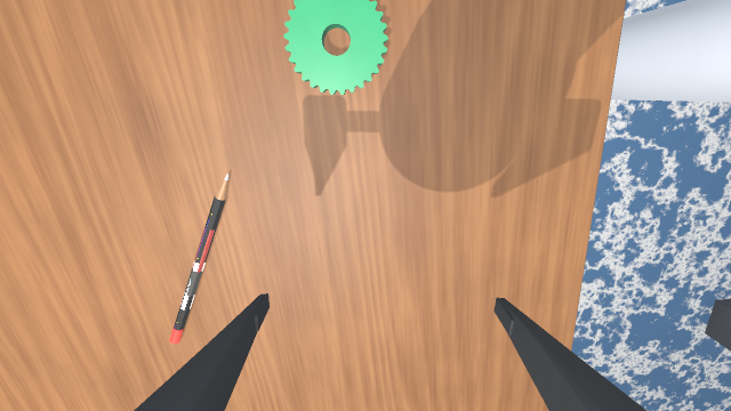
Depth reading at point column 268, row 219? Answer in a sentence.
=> Seen from the camera, point column 268, row 219 lies at a depth of 8.7 in.
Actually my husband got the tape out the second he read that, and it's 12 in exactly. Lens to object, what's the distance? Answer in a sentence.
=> The camera sees point column 268, row 219 at a depth of 12 in.
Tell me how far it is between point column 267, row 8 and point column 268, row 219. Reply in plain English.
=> Straight-line distance, point column 267, row 8 to point column 268, row 219: 7 in.
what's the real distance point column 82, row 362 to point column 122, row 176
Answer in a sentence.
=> Point column 82, row 362 and point column 122, row 176 are 9.4 in apart.
